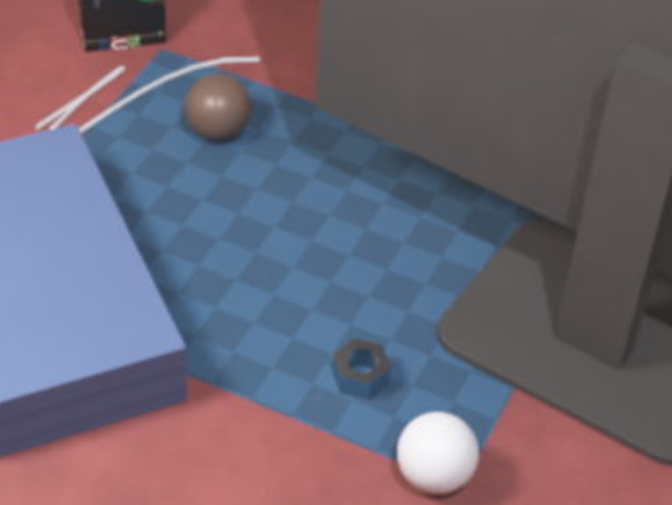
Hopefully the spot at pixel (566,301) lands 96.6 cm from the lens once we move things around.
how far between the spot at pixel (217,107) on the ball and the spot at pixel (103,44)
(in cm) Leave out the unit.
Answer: 17.3
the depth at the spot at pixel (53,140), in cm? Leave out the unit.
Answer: 129.7
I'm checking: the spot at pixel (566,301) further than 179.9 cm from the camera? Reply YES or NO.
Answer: NO
